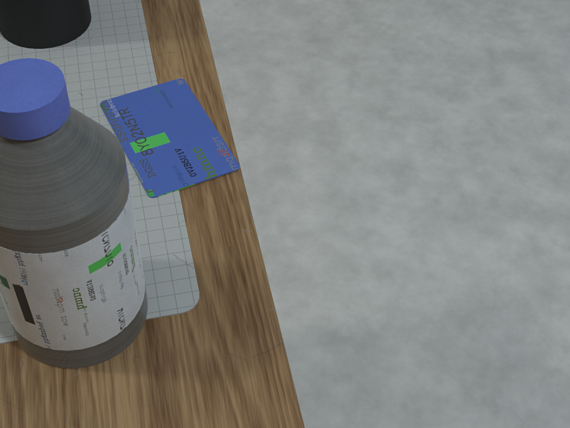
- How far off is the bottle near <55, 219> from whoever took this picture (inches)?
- Around 12.2 inches.
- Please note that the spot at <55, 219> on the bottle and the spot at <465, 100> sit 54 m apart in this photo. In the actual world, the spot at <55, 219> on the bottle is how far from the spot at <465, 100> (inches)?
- It looks closer to 53.6 inches, so I'd double-check that 54 m.
